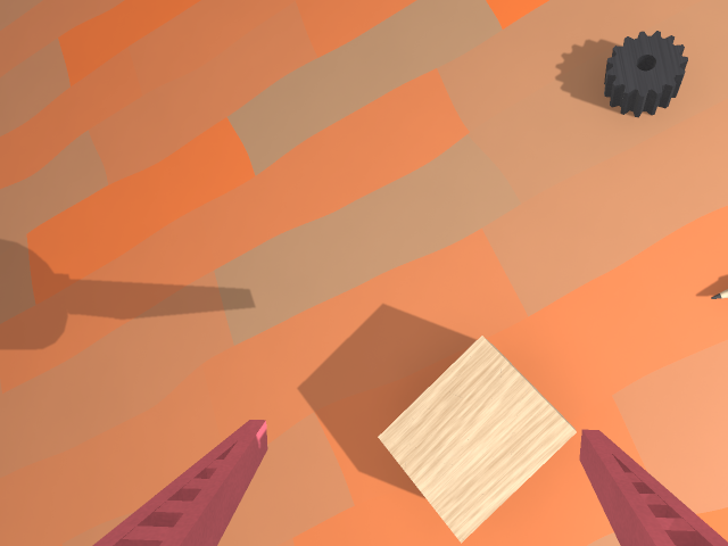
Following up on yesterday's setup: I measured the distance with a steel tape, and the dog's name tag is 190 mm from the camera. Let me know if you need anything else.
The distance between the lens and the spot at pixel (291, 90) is 365 mm.
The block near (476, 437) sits 217 mm from the camera.
